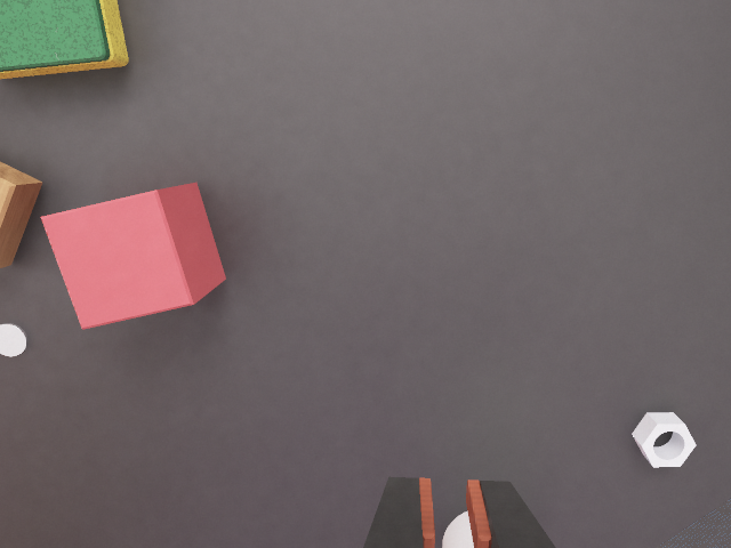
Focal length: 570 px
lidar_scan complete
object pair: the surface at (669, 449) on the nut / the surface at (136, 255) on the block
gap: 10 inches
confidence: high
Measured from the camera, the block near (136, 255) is 9 inches away.
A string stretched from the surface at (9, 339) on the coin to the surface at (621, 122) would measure 11 inches.
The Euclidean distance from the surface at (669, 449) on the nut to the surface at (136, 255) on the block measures 10 inches.
